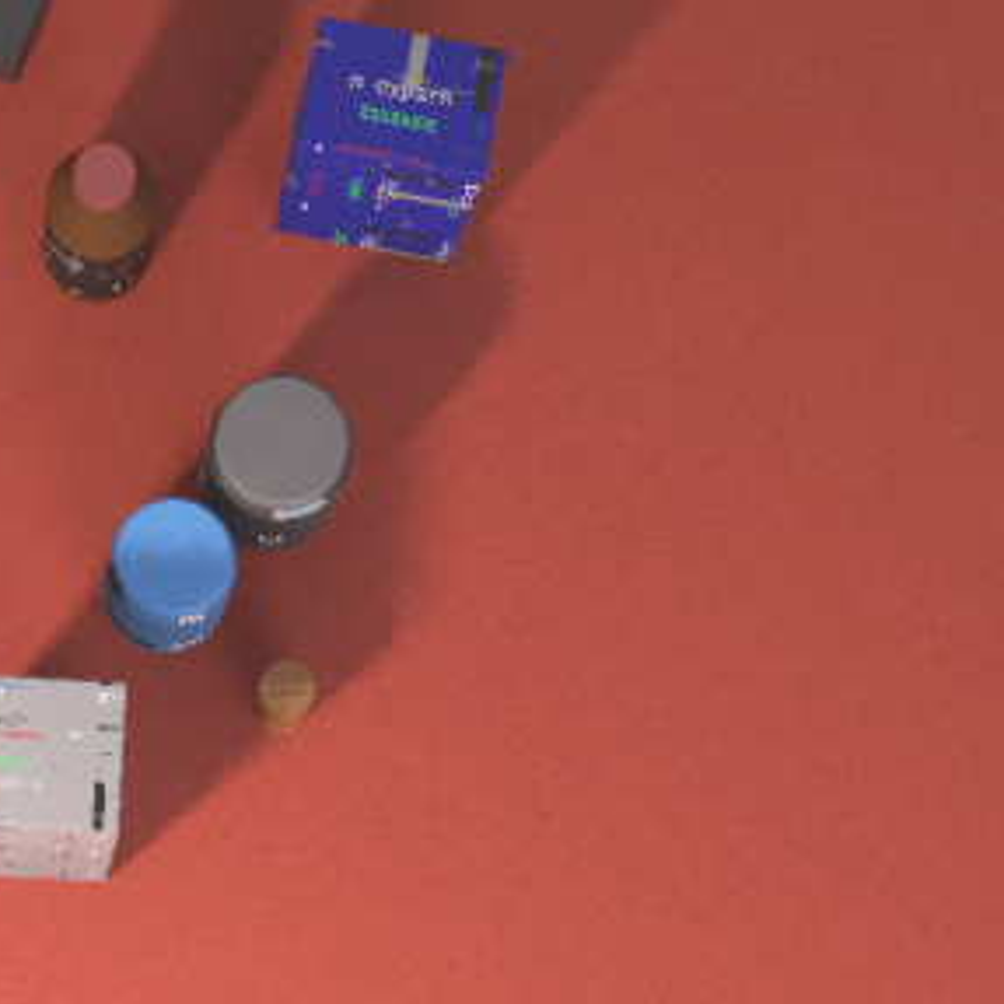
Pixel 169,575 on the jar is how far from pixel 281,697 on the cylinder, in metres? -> 0.09
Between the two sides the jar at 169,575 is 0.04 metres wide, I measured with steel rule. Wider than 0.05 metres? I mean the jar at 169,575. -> No.
